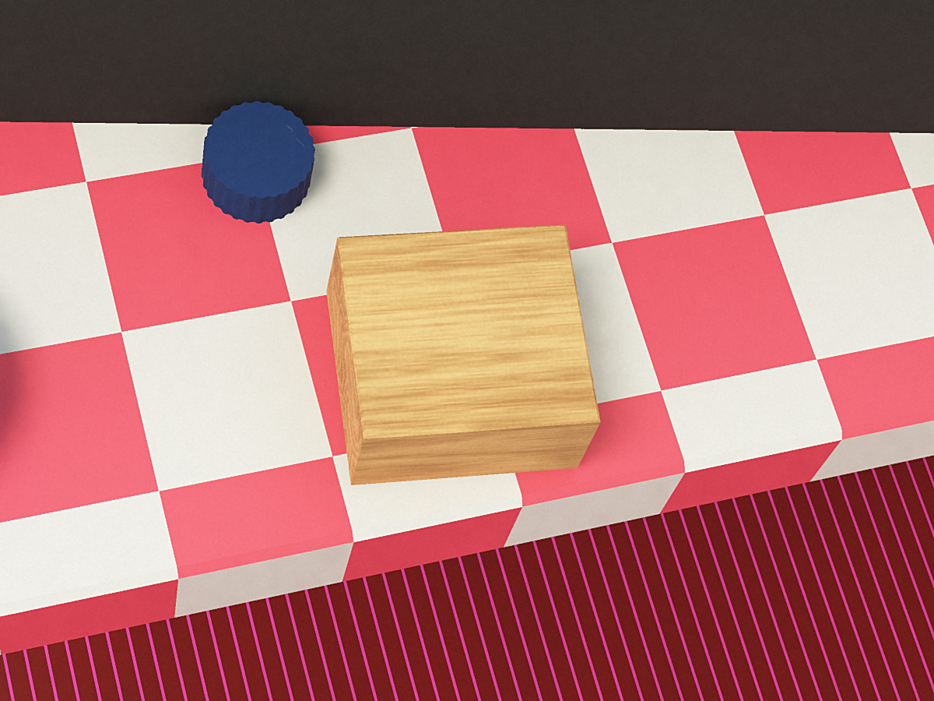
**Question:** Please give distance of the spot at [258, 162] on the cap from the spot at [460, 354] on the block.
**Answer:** 2.7 inches

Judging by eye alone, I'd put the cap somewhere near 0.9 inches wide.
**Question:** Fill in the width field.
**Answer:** 1 inch

